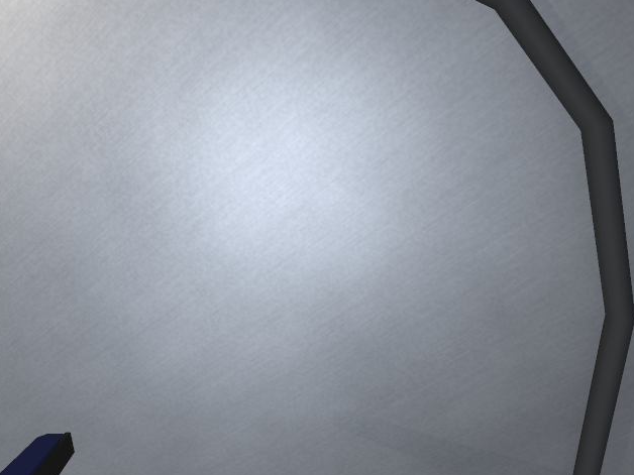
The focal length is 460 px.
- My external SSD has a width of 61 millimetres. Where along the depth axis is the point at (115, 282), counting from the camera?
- The camera is separated from the point at (115, 282) by 100 millimetres.
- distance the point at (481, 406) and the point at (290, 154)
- The Euclidean distance from the point at (481, 406) to the point at (290, 154) measures 68 millimetres.
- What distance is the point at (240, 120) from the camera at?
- Measured from the camera, the point at (240, 120) is 86 millimetres away.
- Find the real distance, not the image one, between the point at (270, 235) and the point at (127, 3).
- Going straight from the point at (270, 235) to the point at (127, 3) covers 49 millimetres.
